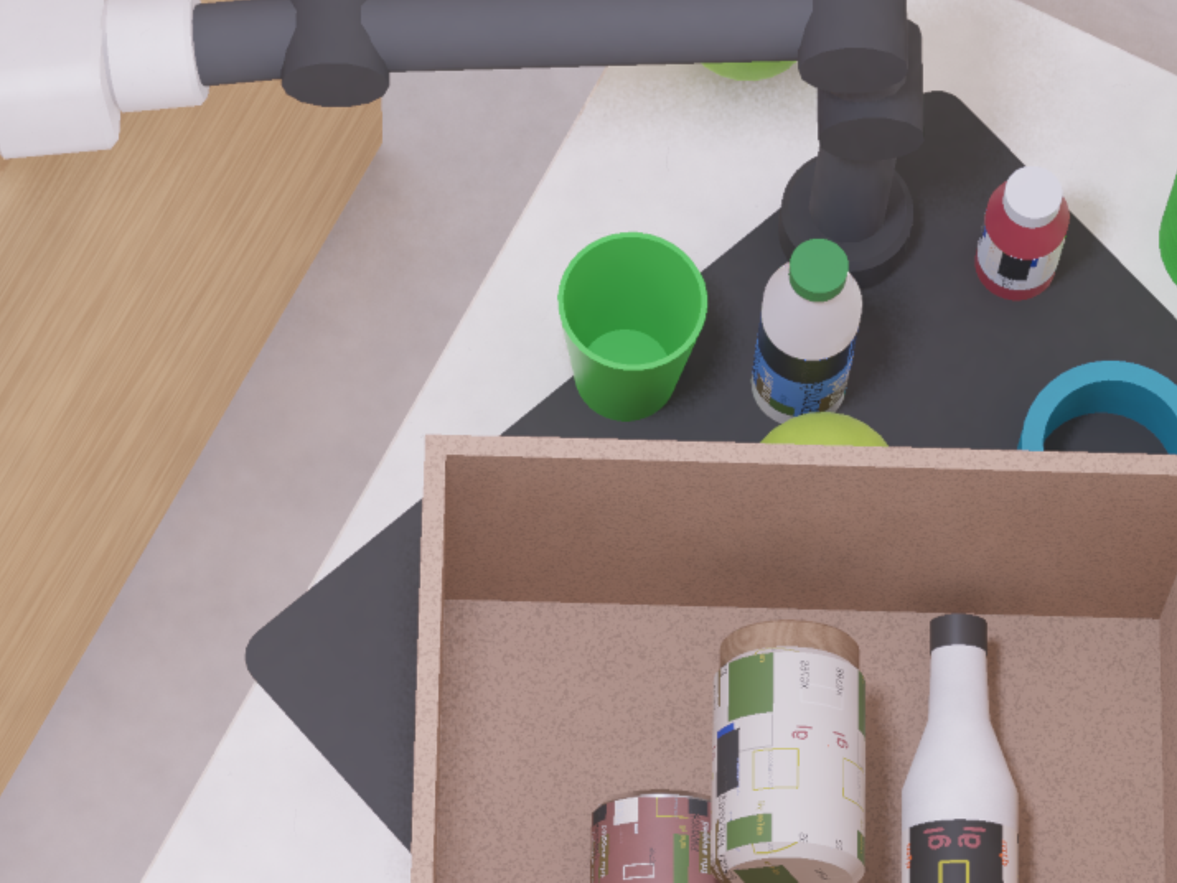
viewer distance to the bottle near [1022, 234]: 2.88 m
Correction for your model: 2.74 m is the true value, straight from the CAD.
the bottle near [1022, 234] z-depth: 2.74 m
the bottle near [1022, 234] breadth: 0.04 m
